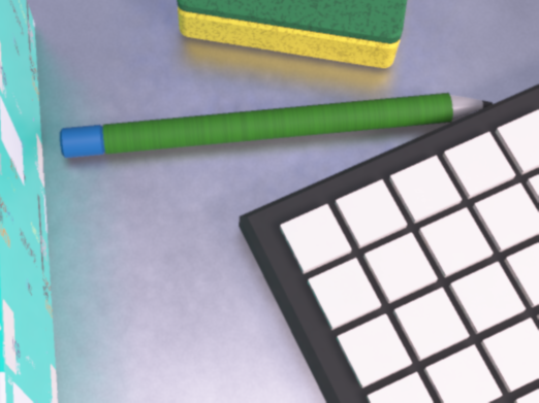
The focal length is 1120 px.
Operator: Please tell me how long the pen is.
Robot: Approx. 14.2 cm
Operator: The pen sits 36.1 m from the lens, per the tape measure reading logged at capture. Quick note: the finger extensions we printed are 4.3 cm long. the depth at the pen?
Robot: I think there's been a mix-up: it looks like 36.1 cm, not 36.1 m.
